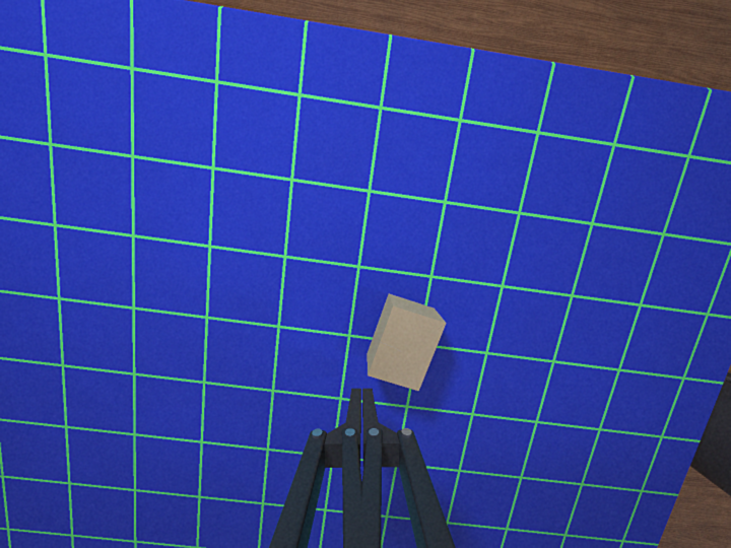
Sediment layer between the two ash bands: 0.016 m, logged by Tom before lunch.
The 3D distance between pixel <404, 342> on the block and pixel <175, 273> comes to 0.154 m.
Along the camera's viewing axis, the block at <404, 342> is 0.168 m out.
